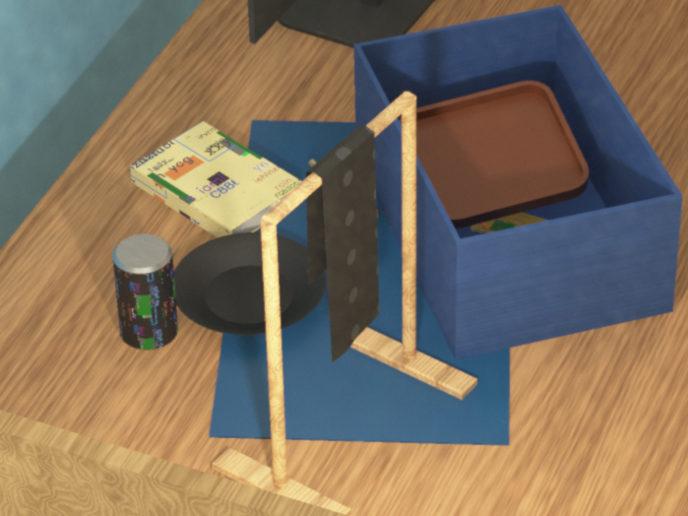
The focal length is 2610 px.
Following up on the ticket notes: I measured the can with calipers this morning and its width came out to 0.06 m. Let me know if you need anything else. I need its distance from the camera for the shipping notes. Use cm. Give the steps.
Real size = 6.0 cm, as given
Edge pixels: (116, 294), (174, 289)
Apparent size = √((174 - 116)² + (294 - 289)²) = 58 px
Depth = focal length · real size / apparent size = 2610 · 6.0 / 58 = 270.0 cm
